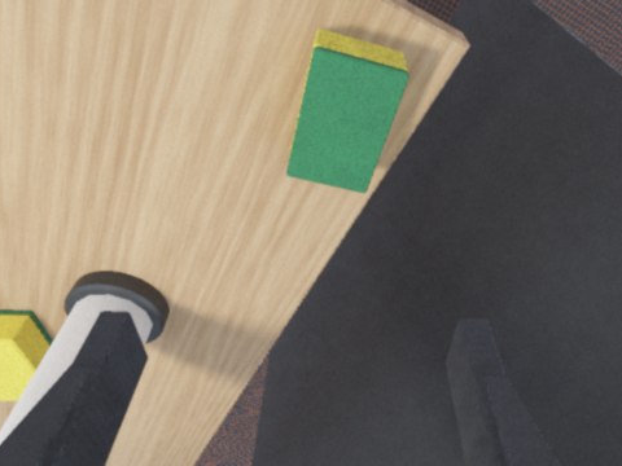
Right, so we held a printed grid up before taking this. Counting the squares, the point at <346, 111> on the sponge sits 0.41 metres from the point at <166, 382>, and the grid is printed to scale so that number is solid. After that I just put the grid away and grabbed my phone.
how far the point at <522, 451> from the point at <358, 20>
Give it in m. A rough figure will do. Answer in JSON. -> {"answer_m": 0.25}
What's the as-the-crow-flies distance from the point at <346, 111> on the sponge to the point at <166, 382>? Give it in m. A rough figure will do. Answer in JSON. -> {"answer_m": 0.41}
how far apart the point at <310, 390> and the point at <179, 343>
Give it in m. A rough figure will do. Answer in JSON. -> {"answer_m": 0.71}
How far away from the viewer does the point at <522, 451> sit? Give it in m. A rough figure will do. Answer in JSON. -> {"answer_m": 0.08}
